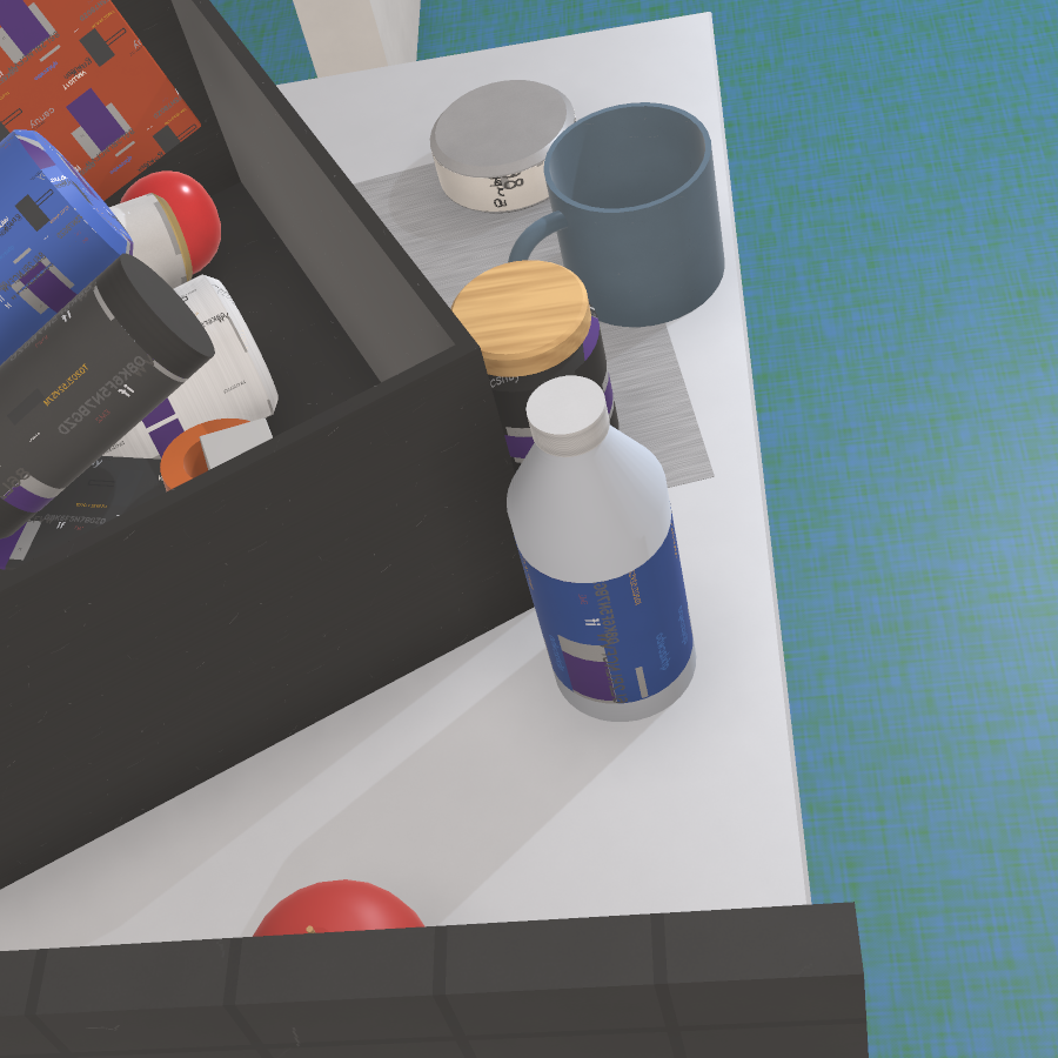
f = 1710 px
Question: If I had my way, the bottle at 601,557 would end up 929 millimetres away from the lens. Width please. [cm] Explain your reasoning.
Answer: Distance ~ 68.5 cm
Endpoints: (524, 569), (674, 527)
Apparent span = sqrt((674 - 524)**2 + (569 - 527)**2) = 156 px
Physical span = distance * apparent span / focal length = 68.5 * 156 / 1710 = 6.2 cm
